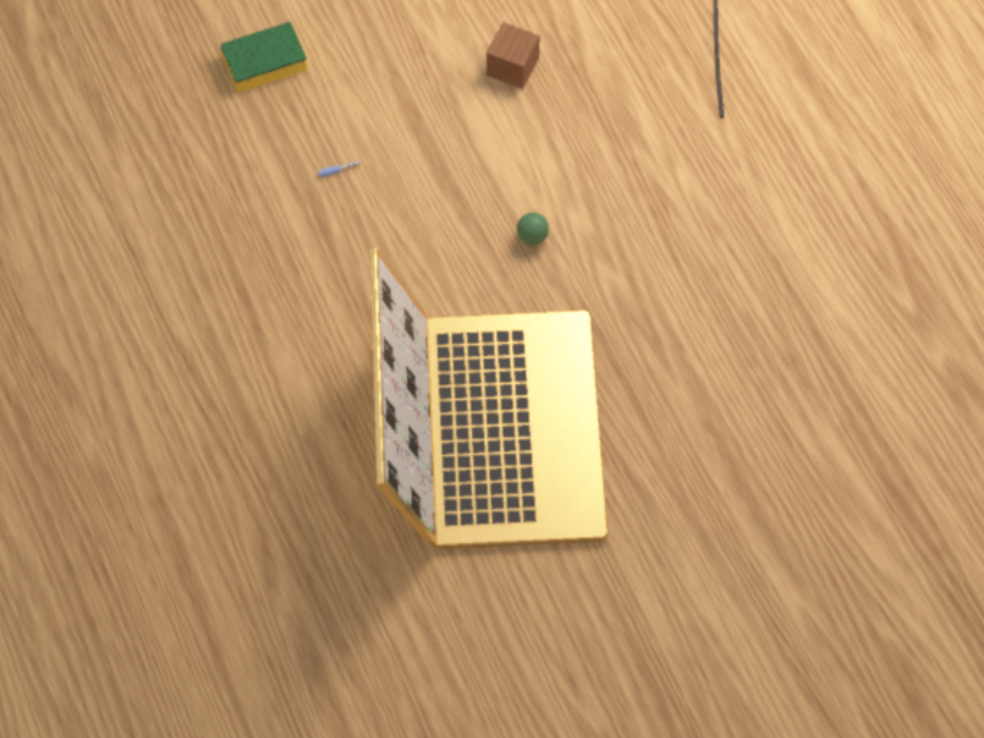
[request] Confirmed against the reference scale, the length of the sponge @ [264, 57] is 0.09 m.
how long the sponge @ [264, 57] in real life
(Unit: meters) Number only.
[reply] 0.09
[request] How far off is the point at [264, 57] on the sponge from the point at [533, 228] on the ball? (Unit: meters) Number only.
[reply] 0.39
